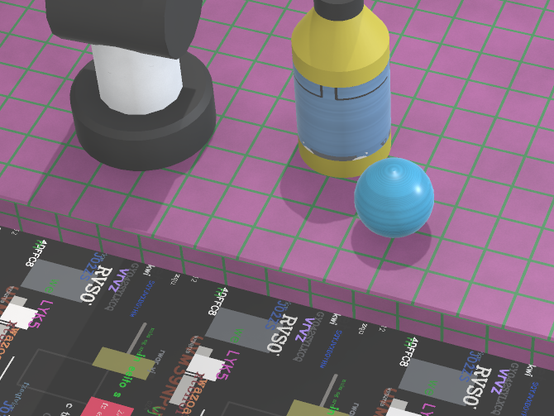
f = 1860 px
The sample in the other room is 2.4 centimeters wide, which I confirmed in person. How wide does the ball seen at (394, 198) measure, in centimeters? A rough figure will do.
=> 5
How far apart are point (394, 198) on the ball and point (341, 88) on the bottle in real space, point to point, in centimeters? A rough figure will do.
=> 7
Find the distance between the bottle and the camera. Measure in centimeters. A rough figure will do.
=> 112
